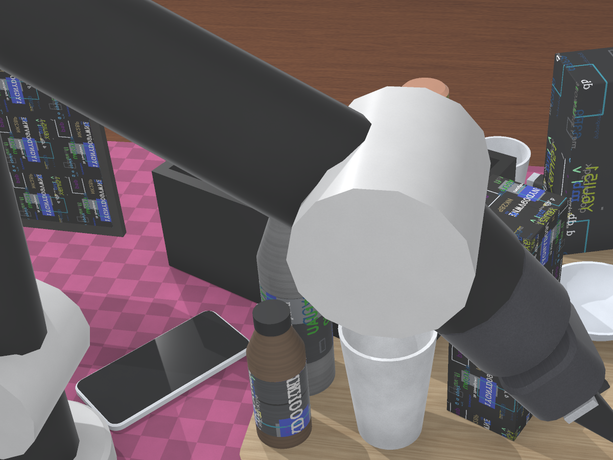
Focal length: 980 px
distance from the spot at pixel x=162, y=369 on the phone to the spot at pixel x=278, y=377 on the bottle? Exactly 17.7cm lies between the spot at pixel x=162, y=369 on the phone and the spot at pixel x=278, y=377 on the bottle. 17.7cm
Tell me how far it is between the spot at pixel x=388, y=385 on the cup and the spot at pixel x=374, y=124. 32.8cm
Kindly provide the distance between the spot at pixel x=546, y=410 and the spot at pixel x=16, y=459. 43.4cm
